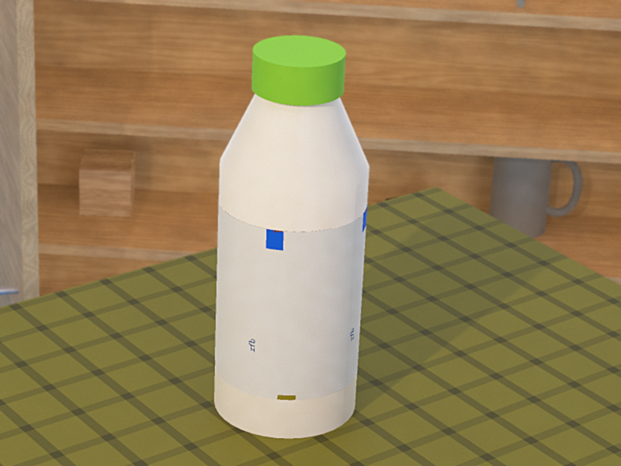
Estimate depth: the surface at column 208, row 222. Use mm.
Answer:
I'd say 2151mm.
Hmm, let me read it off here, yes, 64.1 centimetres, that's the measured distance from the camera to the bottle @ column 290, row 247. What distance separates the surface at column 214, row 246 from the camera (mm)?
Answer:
2179mm.
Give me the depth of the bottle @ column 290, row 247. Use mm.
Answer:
The depth is 641mm.
